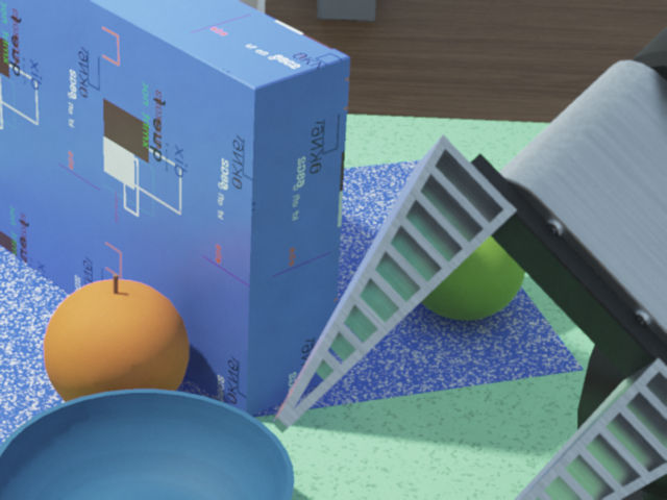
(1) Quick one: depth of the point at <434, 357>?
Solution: About 104.3 cm
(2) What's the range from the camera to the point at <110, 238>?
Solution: About 102.9 cm
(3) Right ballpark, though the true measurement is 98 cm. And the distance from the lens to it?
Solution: 98 cm
